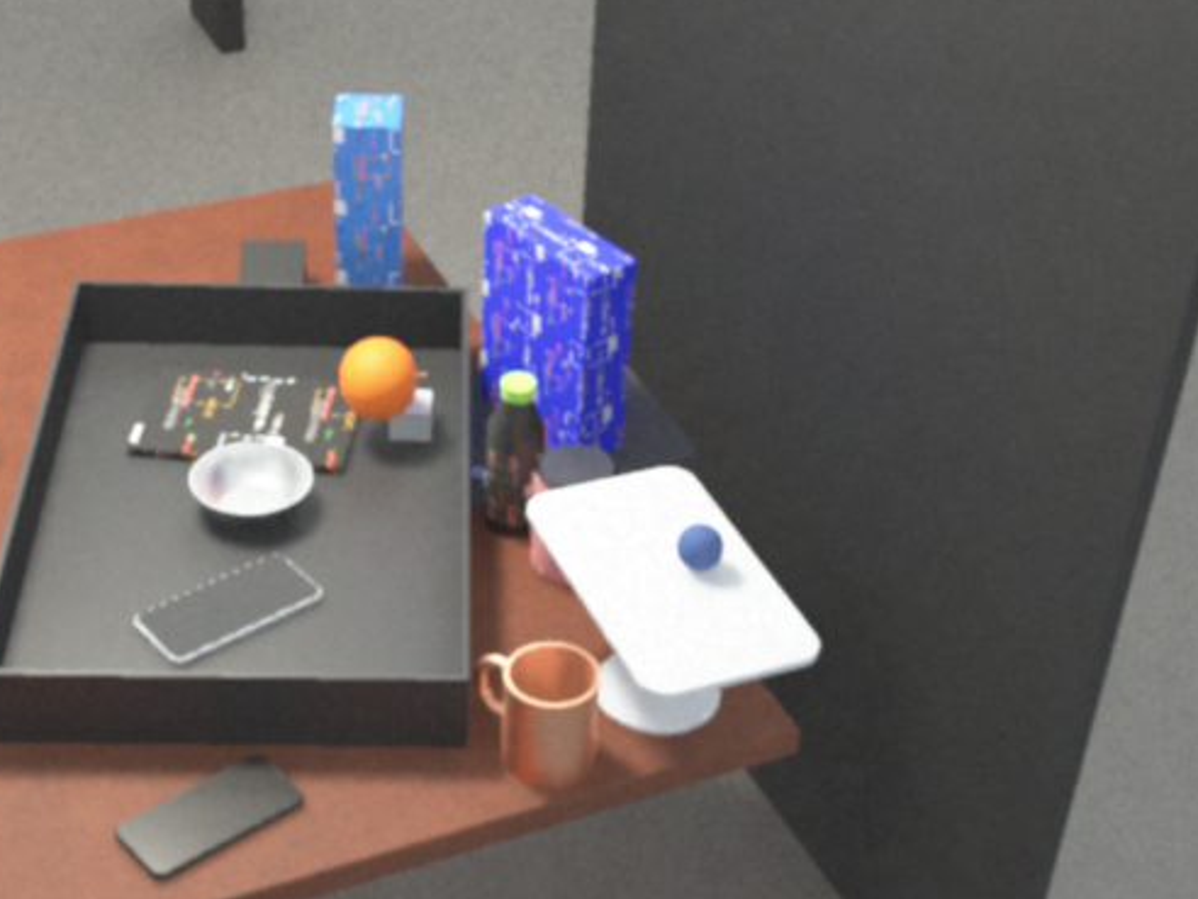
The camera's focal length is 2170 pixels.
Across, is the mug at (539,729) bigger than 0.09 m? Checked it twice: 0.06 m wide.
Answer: no
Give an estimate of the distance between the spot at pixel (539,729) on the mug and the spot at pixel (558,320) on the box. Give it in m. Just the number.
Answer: 0.36
